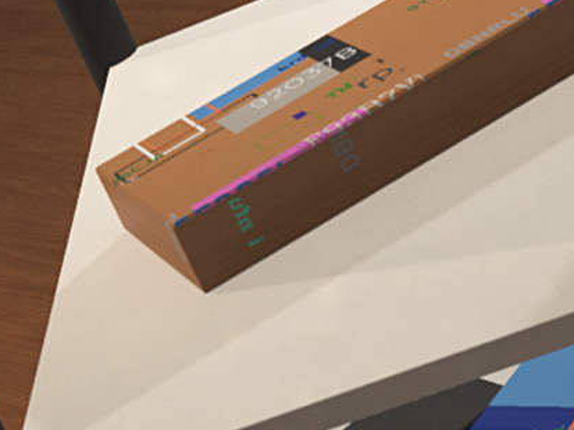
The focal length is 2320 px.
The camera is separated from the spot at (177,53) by 729 millimeters.
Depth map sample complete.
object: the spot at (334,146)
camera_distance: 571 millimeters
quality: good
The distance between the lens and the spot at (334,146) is 571 millimeters.
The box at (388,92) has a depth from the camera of 577 millimeters.
